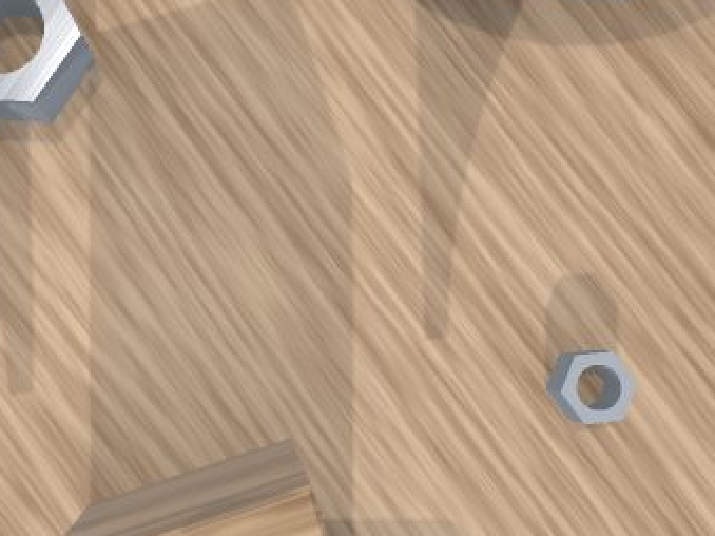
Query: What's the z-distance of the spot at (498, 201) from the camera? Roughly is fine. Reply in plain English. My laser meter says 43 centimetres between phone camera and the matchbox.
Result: It's 18 centimetres away.
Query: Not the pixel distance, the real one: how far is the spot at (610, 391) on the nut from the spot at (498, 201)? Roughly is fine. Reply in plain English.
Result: Just about 5 centimetres.
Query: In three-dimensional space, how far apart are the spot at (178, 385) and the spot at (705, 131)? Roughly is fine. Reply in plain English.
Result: About 15 centimetres, straight-line.
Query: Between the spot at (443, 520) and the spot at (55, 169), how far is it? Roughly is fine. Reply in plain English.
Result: Looks like 13 centimetres.
